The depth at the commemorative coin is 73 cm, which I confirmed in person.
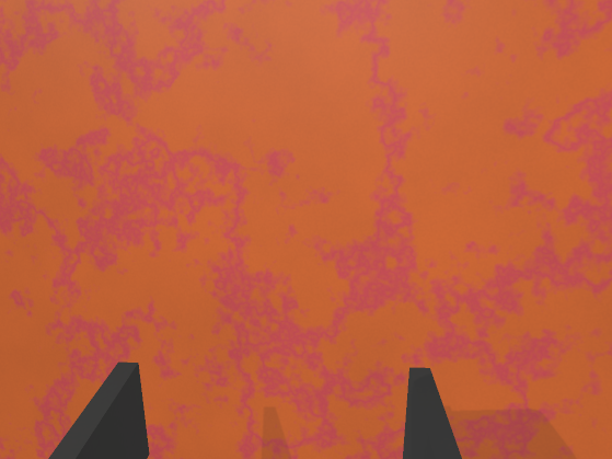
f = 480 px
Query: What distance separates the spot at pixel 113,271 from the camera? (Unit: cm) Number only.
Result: 18.6
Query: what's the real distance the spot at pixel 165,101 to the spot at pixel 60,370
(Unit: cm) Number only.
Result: 11.8
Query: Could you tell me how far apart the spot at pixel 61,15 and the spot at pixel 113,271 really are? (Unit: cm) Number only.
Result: 9.7
